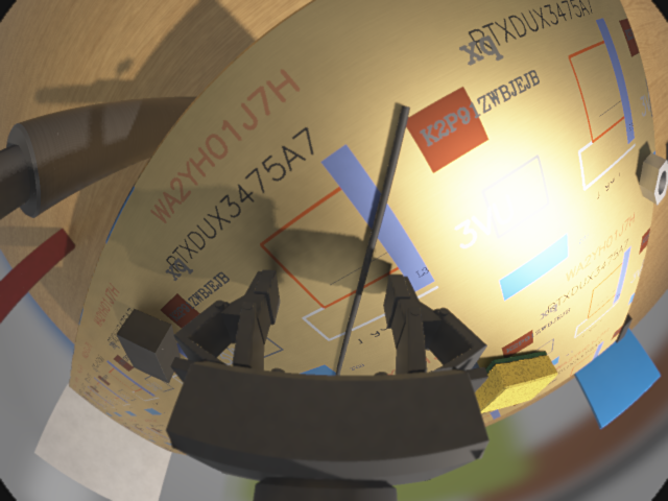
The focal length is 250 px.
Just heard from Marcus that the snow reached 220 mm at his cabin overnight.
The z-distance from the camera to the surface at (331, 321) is 169 mm.
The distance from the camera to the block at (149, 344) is 156 mm.
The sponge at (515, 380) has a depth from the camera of 178 mm.
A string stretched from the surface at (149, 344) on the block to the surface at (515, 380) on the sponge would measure 331 mm.
